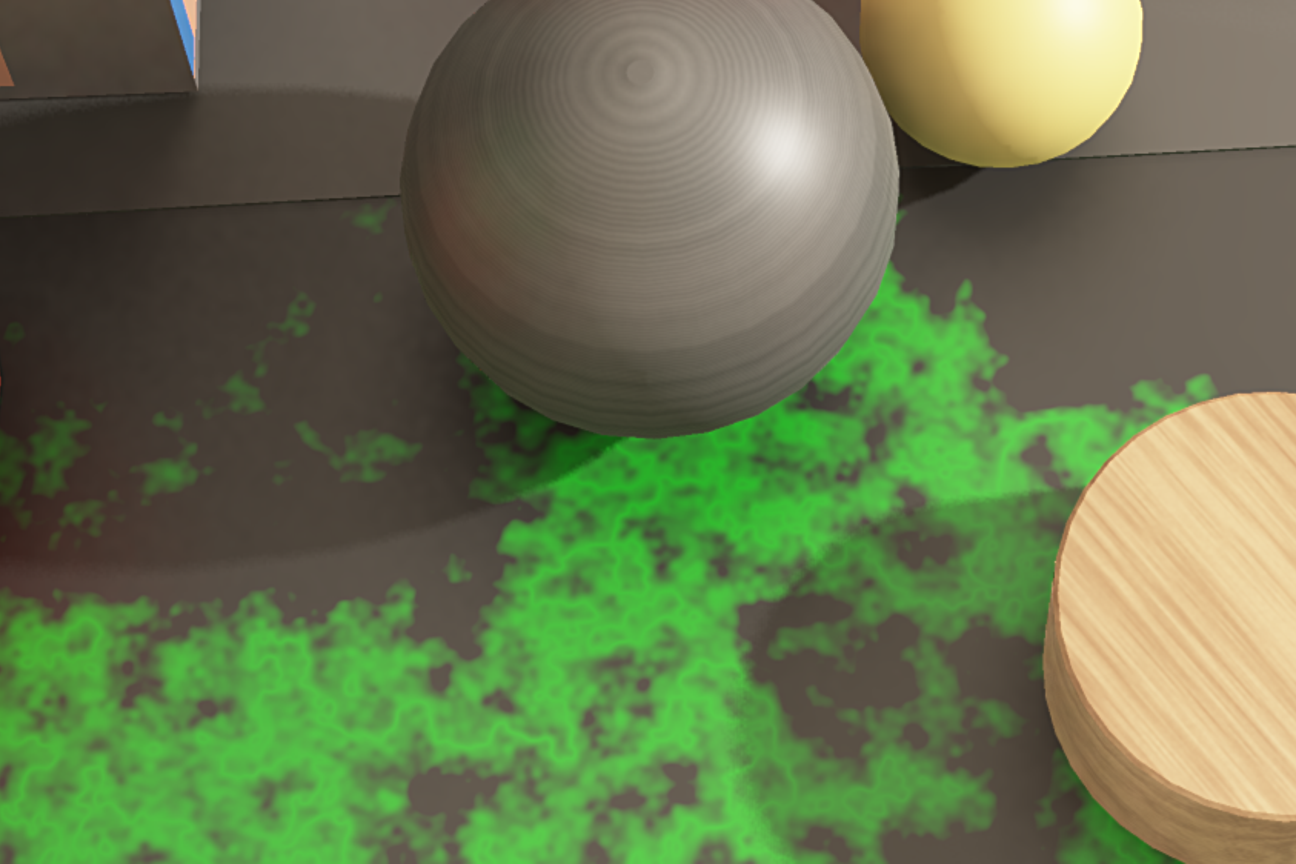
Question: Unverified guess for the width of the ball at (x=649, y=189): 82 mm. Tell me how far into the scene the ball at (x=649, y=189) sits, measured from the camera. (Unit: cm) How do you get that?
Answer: Physical size: about 6.5 cm
Edge pixels: (475, 364), (826, 13)
Size in pixels = sqrt((826 - 475)^2 + (364 - 13)^2) = 496 px
Focal length: about 3960 px
Depth = focal length * physical size / size in pixels = 3960 * 6.5 / 496 = 51.9 cm
